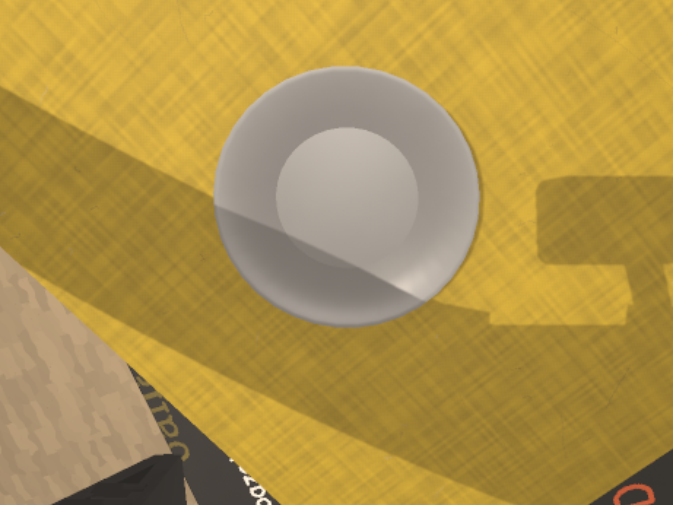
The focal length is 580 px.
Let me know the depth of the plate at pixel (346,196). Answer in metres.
about 0.331 meters
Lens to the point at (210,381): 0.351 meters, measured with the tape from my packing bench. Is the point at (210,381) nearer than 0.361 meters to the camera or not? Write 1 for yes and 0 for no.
1
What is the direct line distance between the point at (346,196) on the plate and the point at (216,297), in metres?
about 0.095 meters
